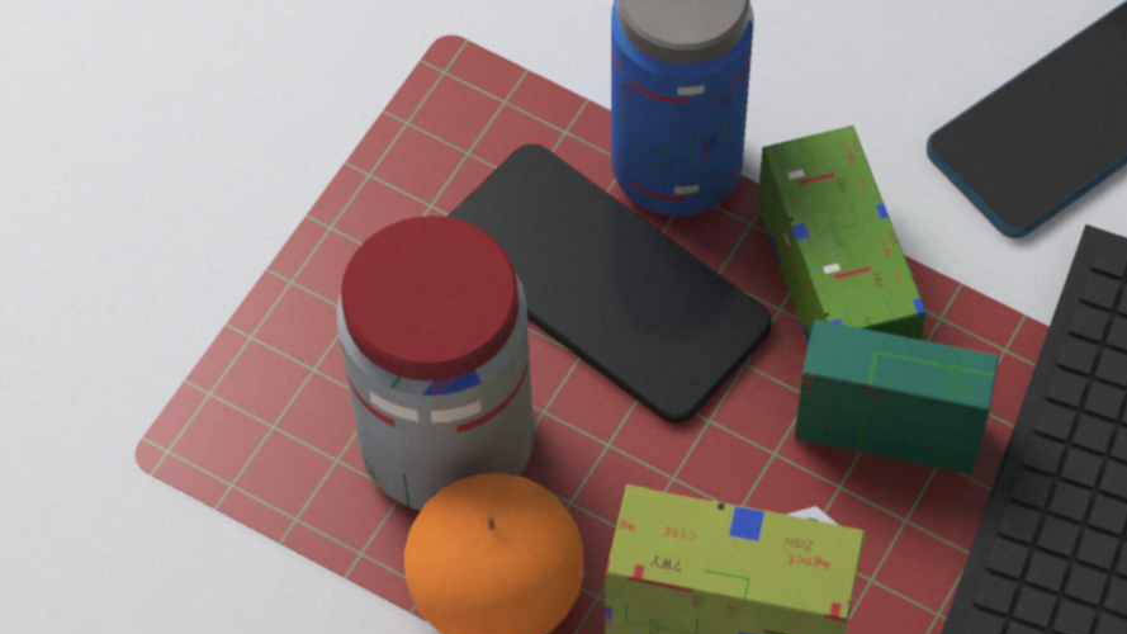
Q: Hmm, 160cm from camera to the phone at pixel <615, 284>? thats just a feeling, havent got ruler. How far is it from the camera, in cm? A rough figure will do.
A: 135cm
